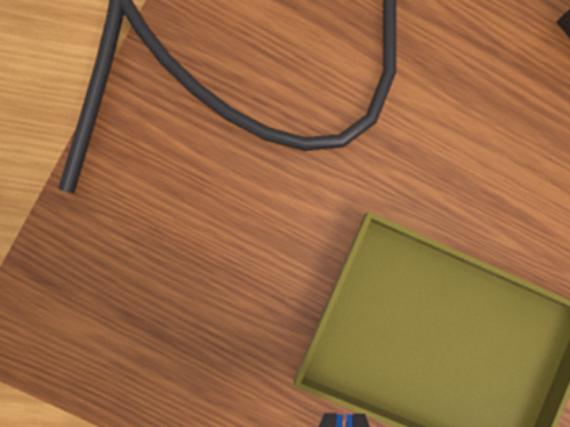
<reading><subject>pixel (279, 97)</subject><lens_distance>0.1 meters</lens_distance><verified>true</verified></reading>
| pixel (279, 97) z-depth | 0.1 meters |
